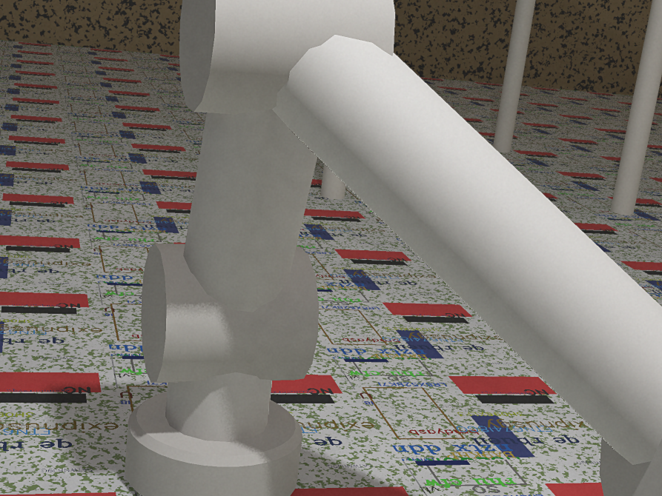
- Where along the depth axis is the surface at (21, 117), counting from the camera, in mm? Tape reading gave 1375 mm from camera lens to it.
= 1375
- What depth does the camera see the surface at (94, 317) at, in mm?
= 711
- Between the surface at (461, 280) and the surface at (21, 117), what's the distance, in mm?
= 1097
